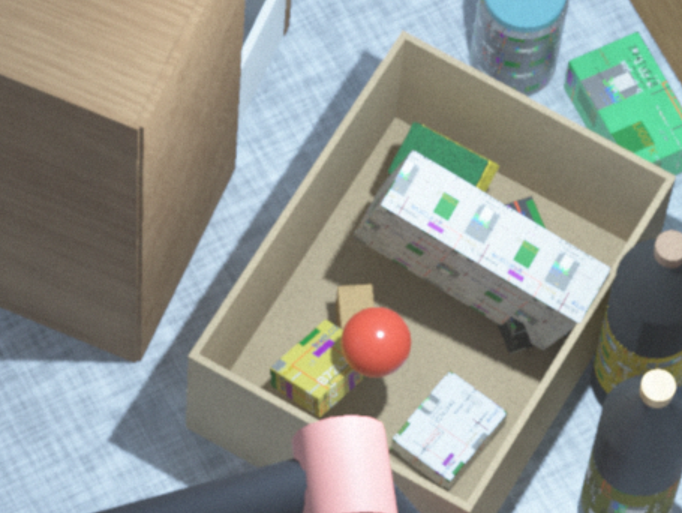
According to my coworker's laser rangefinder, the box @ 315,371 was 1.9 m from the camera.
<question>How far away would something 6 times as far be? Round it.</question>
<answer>11.4 m</answer>
